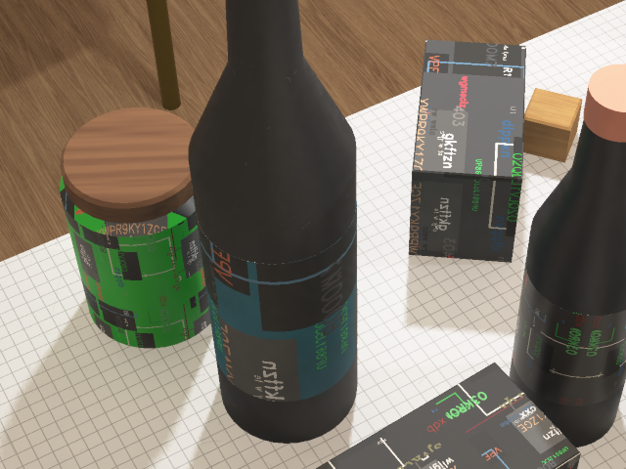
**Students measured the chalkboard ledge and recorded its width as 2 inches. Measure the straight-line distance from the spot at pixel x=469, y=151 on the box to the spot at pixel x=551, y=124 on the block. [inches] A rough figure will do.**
4 inches.

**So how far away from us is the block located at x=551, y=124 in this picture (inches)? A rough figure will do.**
32 inches.

